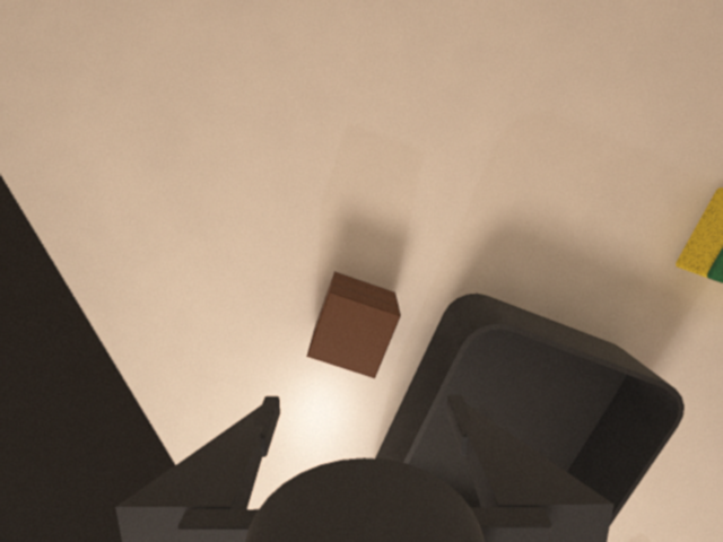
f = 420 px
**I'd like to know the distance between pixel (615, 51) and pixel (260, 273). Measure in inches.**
about 11.8 in

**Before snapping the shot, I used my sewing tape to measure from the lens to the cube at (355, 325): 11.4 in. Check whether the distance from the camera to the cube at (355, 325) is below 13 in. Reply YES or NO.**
YES

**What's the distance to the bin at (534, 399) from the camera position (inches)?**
about 14.2 in

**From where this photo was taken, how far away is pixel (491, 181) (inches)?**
about 12.4 in

